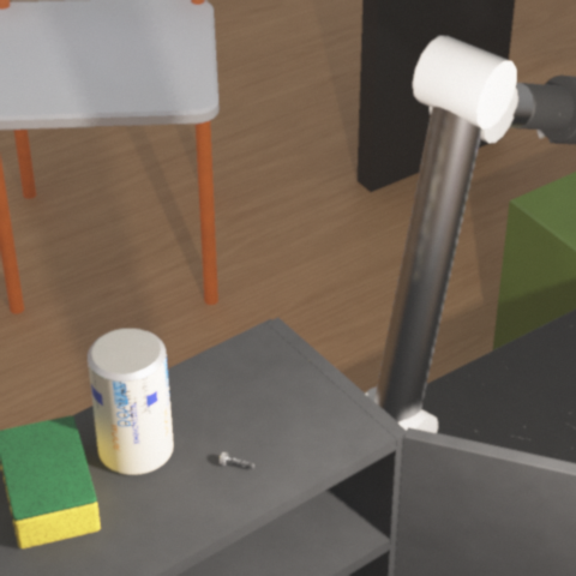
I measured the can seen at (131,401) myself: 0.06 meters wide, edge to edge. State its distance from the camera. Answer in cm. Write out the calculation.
Physical size = 6.0 cm (from the question)
Edges: (94, 405), (169, 397)
Apparent size = sqrt((169 - 94)^2 + (405 - 397)^2) = 75 px
Focal length ≈ 1490 px
Depth = focal length * physical size / apparent size = 1490 * 6.0 / 75 = 119.2 cm
